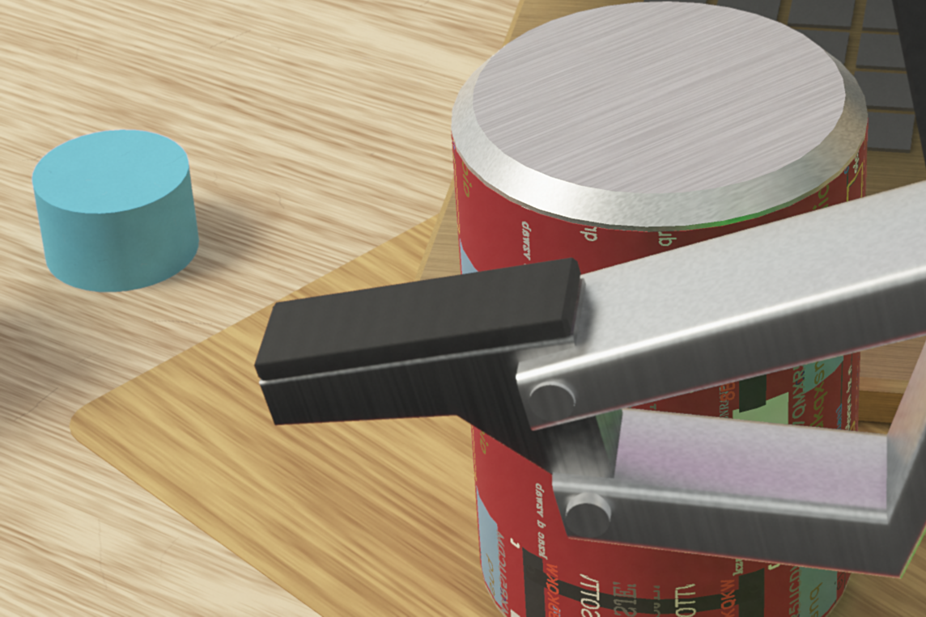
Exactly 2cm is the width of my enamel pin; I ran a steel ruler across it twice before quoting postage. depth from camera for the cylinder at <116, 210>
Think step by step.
Actual size ≈ 3.6 cm
Edge pixels: (39, 223), (193, 198)
Size in the image = √((193 - 39)² + (223 - 198)²) = 156 px
Focal length ≈ 2790 px
Depth = focal length · actual size / size in the image = 2790 · 3.6 / 156 = 64.4 cm
